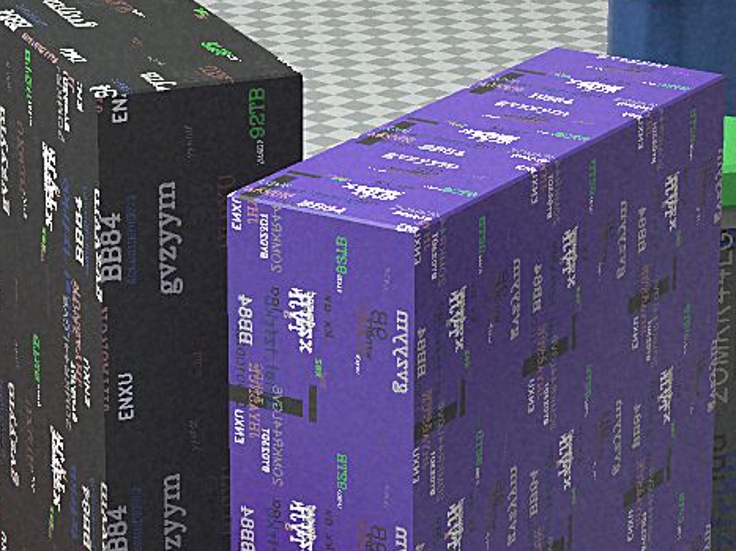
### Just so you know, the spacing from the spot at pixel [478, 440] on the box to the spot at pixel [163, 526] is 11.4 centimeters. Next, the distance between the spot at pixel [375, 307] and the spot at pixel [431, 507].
5.7 centimeters.

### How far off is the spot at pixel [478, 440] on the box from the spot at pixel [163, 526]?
11.4 centimeters.

